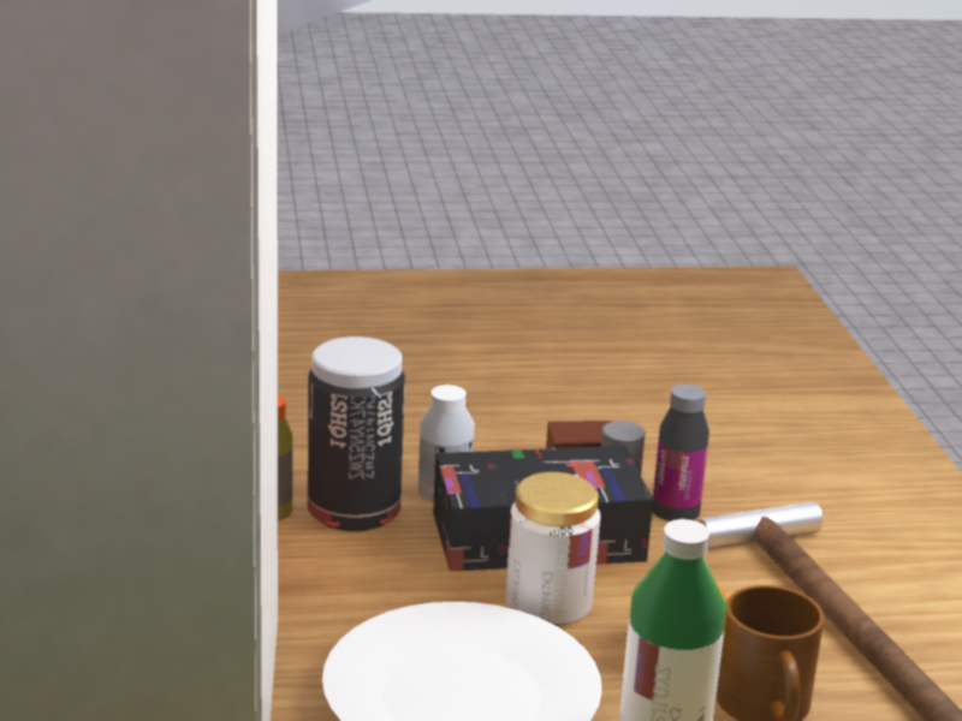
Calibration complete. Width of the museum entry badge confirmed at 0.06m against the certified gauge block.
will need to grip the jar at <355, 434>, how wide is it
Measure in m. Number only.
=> 0.08
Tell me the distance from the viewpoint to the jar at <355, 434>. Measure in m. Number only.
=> 1.47
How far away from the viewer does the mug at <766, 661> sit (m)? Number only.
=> 1.26
